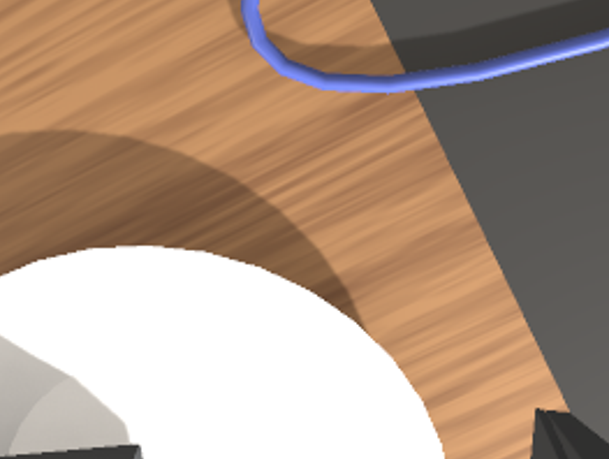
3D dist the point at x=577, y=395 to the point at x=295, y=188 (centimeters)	12
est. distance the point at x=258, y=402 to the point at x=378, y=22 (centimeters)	14
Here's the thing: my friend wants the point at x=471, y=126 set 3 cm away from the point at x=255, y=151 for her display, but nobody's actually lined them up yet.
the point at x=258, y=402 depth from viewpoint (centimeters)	28
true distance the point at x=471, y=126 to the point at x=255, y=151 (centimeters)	7
